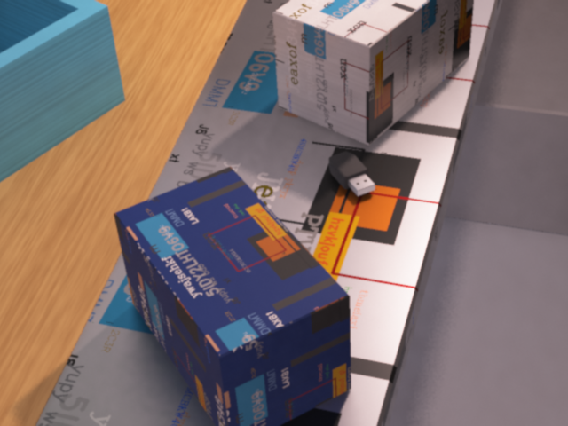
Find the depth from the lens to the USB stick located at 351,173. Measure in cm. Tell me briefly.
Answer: Roughly 62.8 cm.
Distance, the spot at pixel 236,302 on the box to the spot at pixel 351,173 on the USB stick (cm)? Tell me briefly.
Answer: That's roughly 18.1 cm.
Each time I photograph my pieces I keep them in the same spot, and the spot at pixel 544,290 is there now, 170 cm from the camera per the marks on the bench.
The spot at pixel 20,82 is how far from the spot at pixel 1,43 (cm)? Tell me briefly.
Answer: It comes to 14.4 cm.
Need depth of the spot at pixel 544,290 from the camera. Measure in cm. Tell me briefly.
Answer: That's 170 cm.
